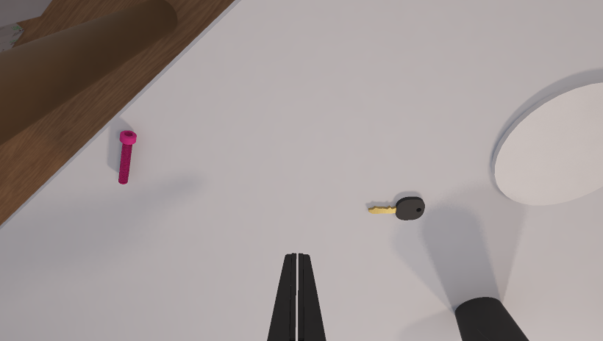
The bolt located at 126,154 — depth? approx. 0.203 meters
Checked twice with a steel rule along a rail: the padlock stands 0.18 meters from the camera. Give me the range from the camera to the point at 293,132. approx. 0.202 meters
